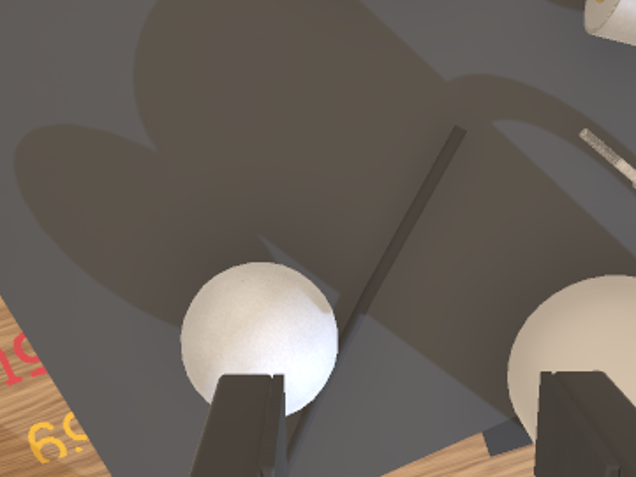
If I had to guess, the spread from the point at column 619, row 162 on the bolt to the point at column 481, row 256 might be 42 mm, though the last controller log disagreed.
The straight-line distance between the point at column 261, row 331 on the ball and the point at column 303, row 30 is 112 mm.
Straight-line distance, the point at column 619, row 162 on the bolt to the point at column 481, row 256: 62 mm.
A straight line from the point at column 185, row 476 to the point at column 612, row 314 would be 184 mm long.
